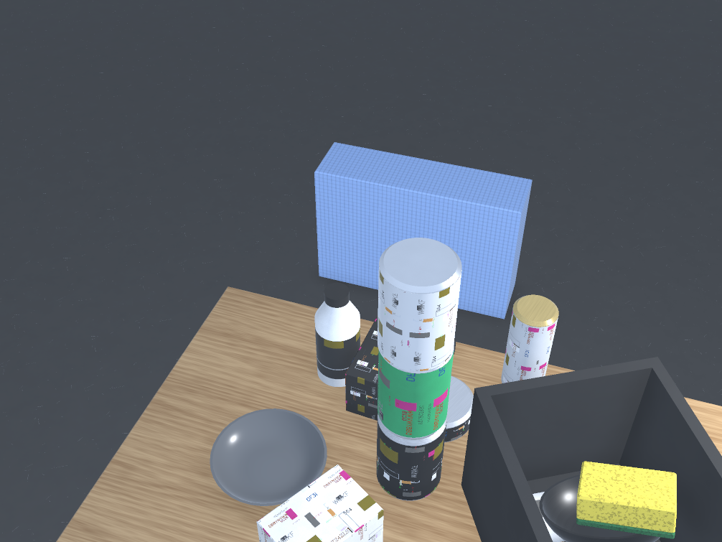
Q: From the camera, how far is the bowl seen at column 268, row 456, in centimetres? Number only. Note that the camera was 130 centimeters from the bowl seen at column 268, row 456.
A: 130
